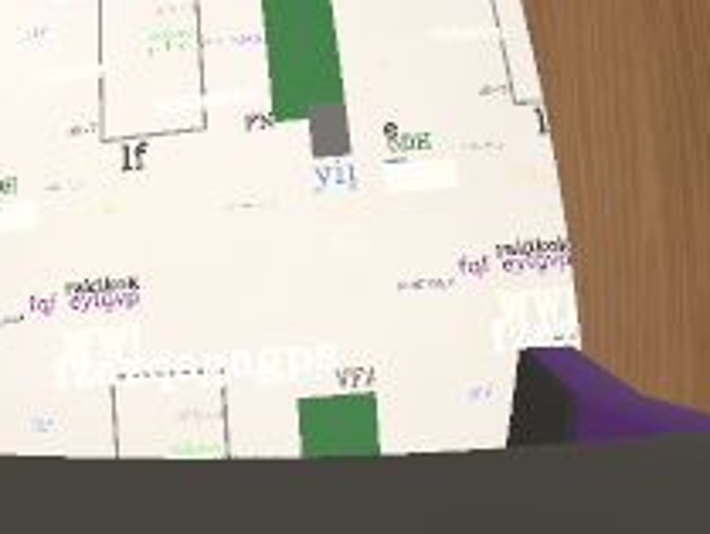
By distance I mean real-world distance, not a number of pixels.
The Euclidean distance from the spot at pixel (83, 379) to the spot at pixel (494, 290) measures 129mm.
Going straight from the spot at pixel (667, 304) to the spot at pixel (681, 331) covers 10mm.
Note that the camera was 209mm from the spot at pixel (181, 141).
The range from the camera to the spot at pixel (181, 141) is 209mm.
